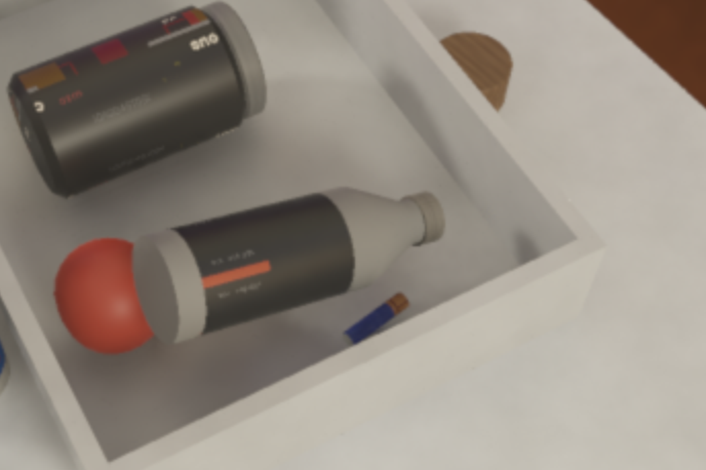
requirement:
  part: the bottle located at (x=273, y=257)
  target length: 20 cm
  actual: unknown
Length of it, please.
18.1 cm
